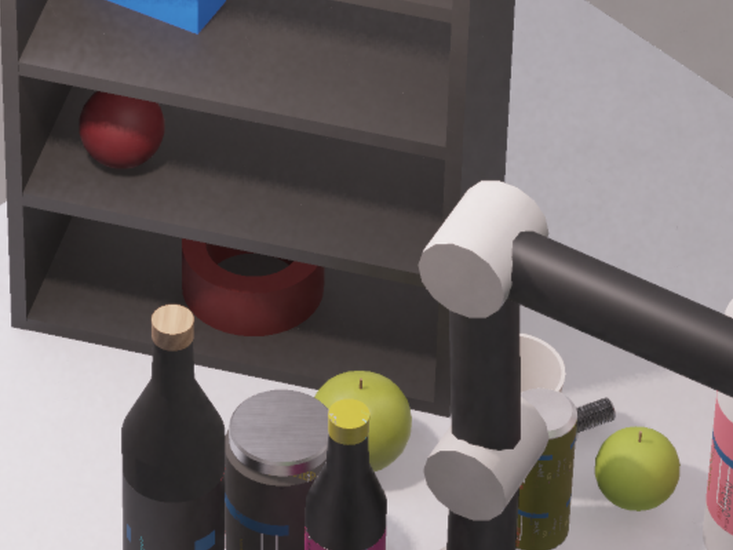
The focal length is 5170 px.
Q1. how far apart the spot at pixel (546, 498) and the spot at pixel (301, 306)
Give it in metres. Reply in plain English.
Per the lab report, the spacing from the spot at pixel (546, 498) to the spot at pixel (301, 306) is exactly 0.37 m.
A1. Based on your figure, 0.37 m.

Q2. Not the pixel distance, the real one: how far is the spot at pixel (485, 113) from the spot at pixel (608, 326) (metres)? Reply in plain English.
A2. It comes to 0.44 m.

